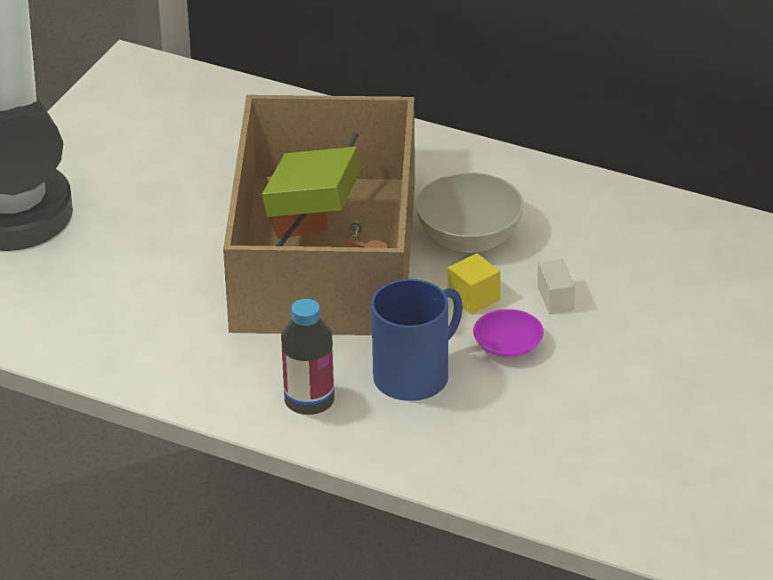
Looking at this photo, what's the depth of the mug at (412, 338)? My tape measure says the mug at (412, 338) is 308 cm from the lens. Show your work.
Distance from the camera ≈ 308.0 cm (as stated)
Answer: 308.0 cm
